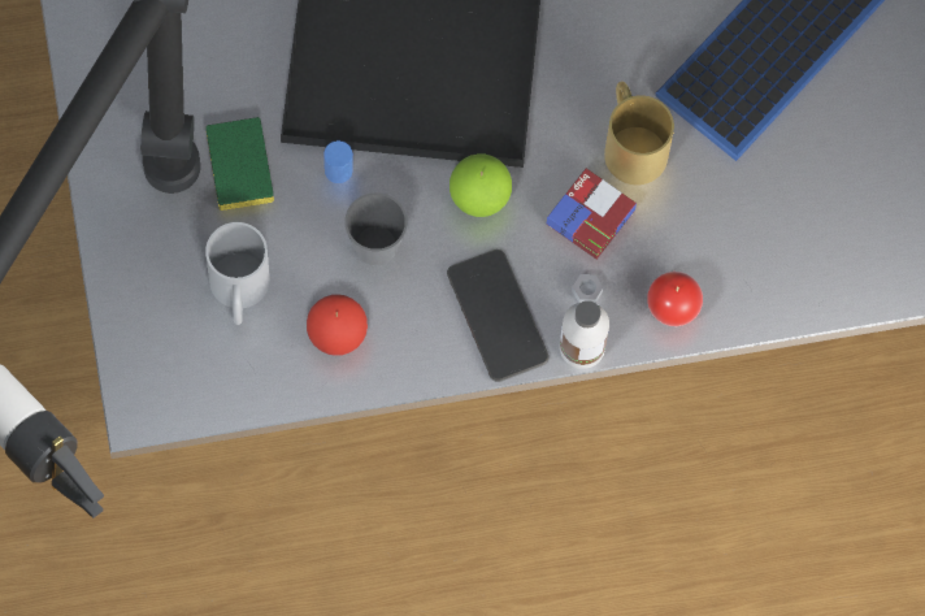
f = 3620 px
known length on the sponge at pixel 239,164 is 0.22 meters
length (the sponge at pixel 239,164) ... 0.22 meters
